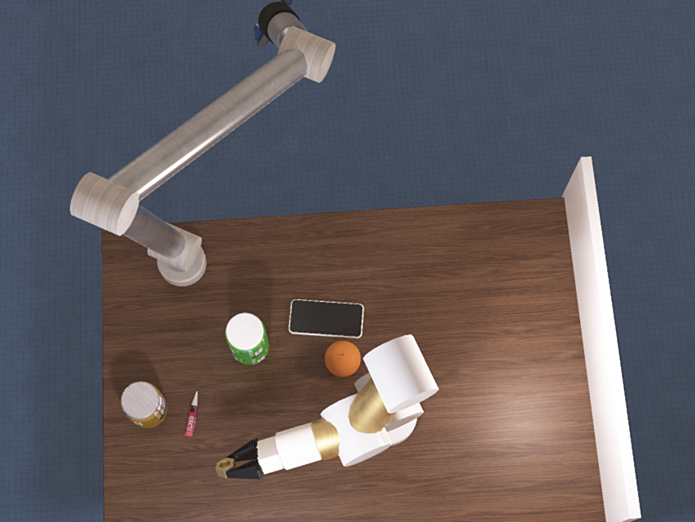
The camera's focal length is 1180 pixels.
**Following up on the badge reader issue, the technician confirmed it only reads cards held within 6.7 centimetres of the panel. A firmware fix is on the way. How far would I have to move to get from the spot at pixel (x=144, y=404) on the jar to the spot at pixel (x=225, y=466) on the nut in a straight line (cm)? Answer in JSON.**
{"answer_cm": 24}

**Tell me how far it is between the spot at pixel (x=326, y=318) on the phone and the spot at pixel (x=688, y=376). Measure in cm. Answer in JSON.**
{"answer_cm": 125}

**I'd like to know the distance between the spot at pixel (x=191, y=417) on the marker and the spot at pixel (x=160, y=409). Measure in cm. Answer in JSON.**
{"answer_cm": 8}

